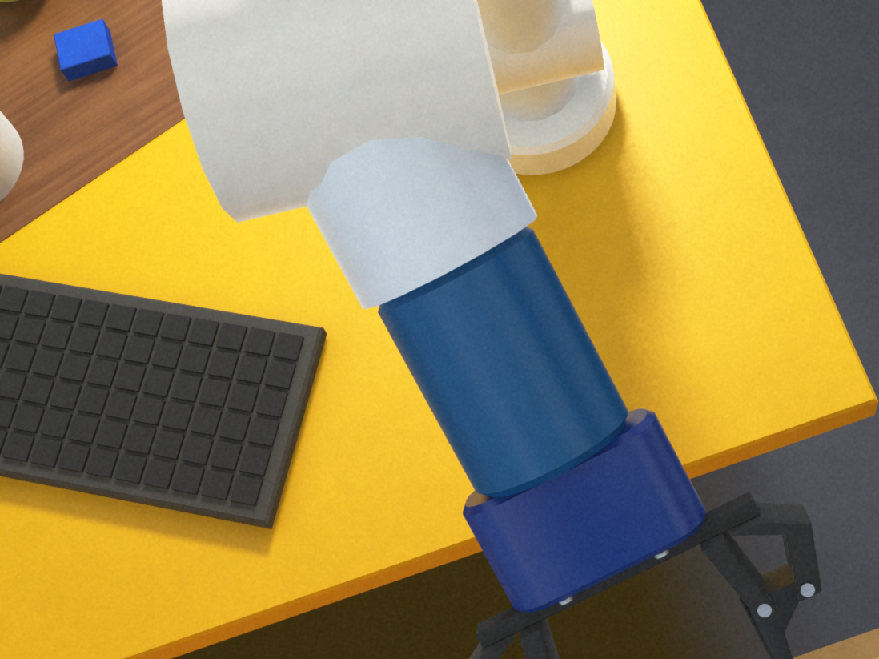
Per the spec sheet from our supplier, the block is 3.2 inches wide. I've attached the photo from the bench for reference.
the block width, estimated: 3.2 inches.
